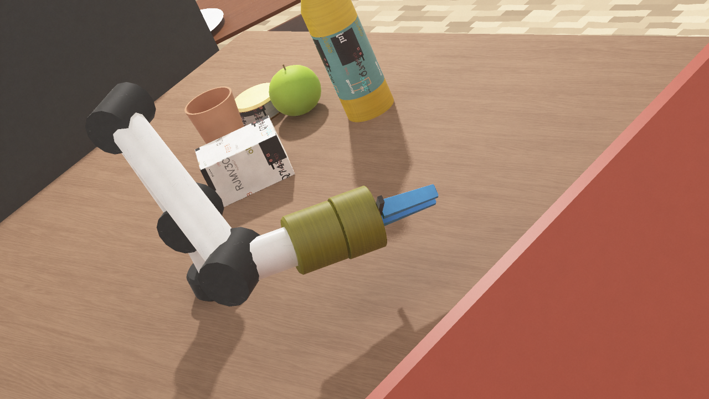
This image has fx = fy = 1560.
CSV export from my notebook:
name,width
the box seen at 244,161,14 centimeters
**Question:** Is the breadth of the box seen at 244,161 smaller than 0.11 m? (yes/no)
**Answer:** no

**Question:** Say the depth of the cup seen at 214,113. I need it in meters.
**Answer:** ~2.69 m

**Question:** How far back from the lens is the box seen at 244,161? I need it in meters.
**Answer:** ~2.6 m

